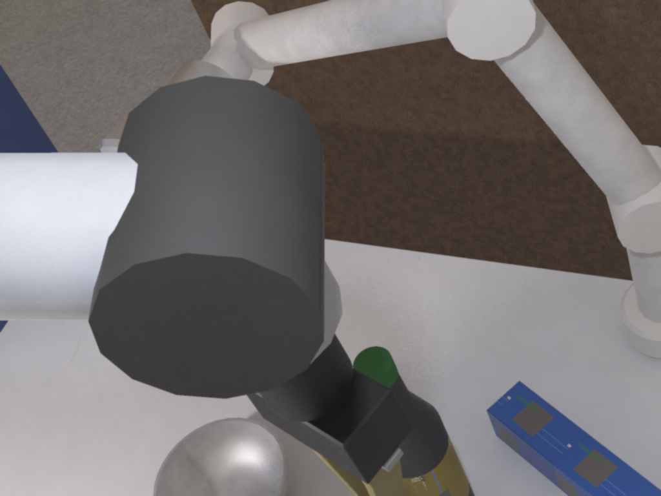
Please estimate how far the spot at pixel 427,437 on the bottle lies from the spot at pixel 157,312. 17.6 inches
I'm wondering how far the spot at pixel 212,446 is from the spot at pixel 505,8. 21.4 inches
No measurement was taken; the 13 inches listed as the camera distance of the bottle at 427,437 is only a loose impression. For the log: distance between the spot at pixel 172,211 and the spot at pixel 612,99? 41.4 inches
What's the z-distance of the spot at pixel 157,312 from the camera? 21 inches
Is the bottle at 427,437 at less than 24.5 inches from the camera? no
